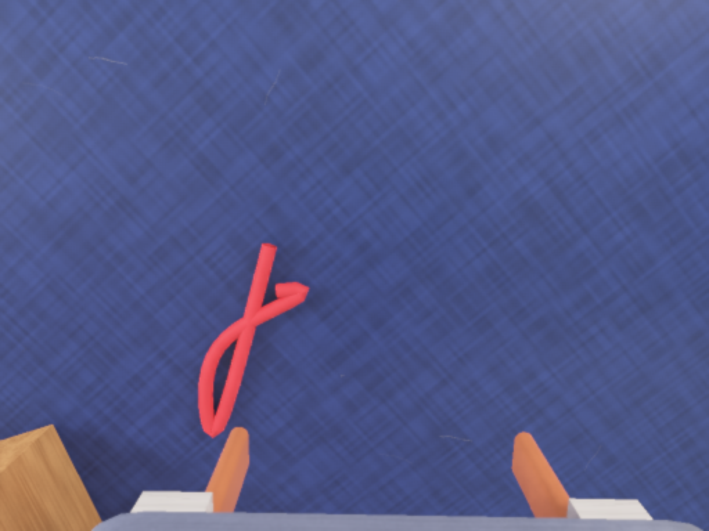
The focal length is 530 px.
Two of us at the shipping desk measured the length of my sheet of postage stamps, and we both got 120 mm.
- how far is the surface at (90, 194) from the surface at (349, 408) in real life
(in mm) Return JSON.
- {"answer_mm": 152}
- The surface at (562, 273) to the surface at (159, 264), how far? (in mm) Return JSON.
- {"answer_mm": 181}
